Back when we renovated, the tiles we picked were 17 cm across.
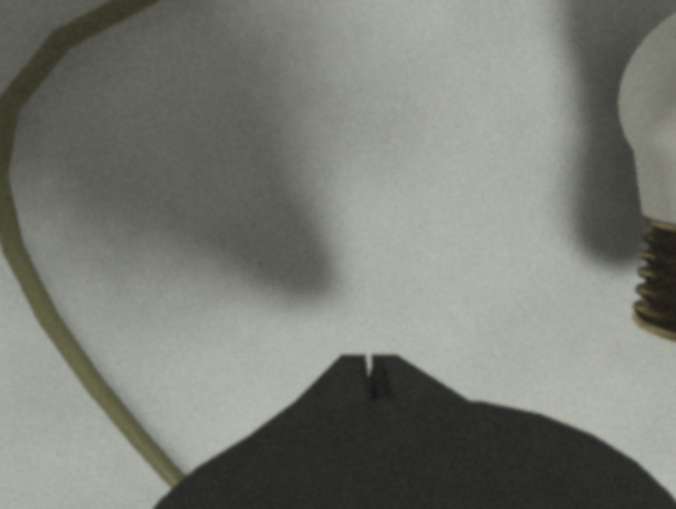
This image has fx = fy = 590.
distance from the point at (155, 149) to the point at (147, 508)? 8.7 cm
